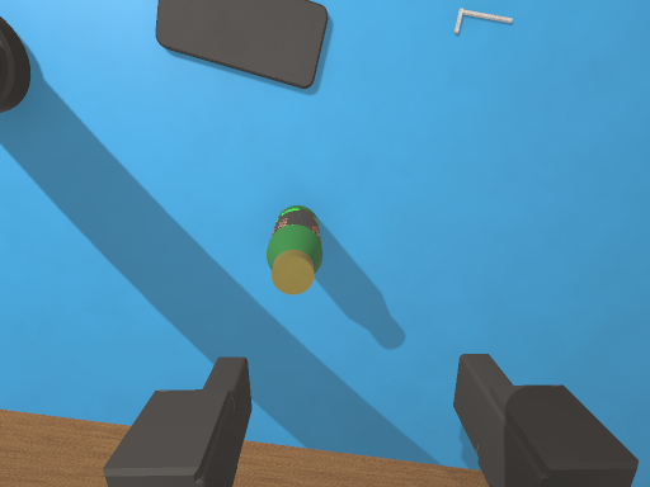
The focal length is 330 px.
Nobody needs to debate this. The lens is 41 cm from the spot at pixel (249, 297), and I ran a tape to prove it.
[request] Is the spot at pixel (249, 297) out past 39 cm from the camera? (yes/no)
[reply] Yes.
